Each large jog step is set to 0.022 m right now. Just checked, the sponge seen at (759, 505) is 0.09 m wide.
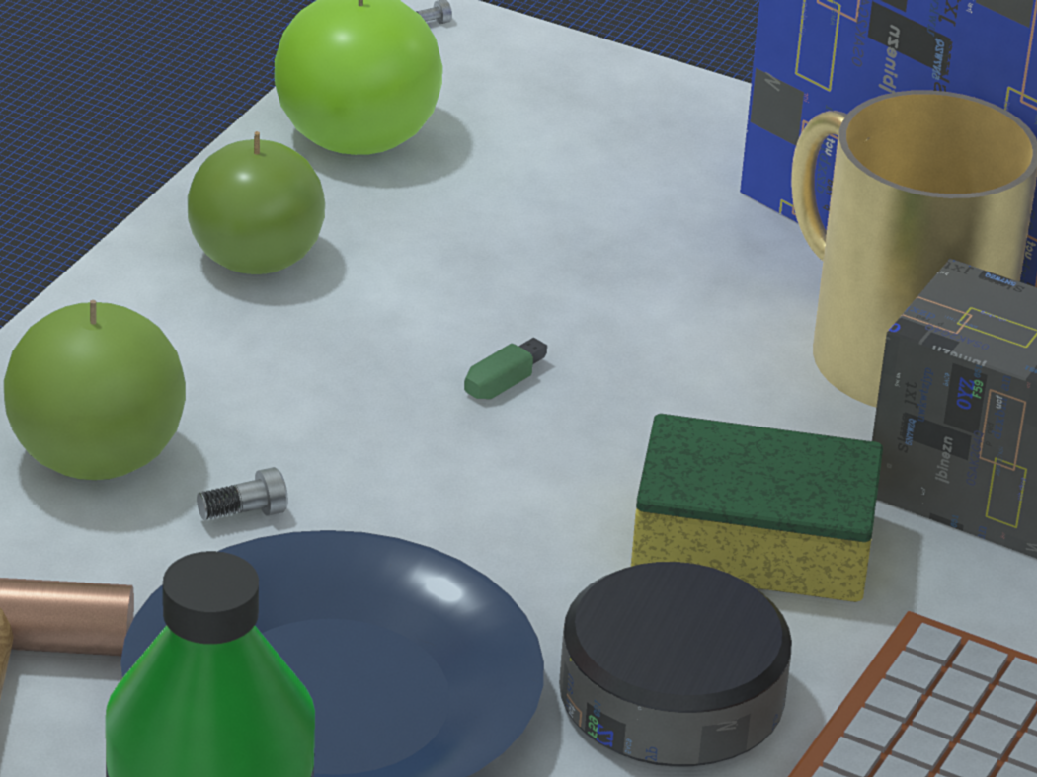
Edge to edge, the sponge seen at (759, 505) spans 0.09 m.
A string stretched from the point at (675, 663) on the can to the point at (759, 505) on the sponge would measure 0.1 m.
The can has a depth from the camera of 1.33 m.
